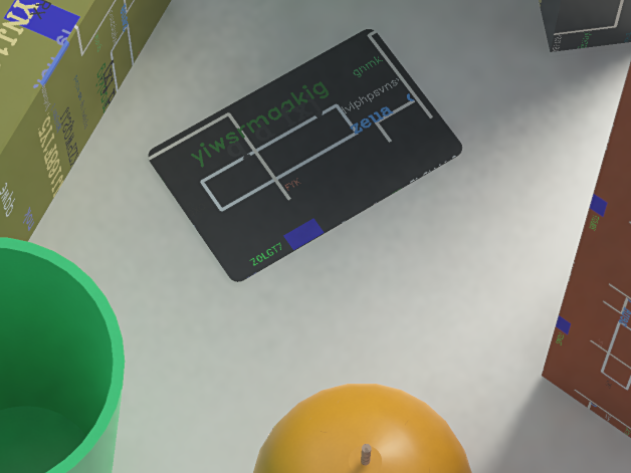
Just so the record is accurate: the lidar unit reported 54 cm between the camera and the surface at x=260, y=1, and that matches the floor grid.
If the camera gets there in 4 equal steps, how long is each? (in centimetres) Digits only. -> 13.5
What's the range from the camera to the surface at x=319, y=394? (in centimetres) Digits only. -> 45.9
